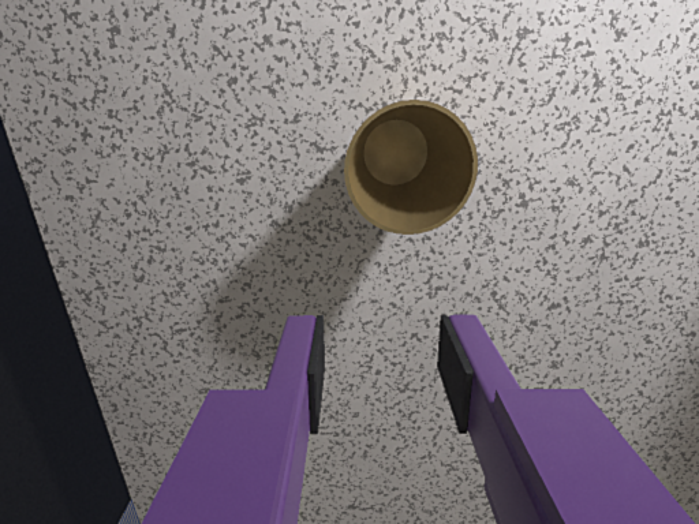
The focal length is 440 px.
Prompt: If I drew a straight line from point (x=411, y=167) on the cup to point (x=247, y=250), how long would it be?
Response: Straight line: 17.3 centimeters.

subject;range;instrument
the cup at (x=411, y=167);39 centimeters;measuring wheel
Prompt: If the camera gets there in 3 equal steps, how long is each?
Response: That would be 13 centimeters.

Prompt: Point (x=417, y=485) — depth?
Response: Depth: 52.7 centimeters.

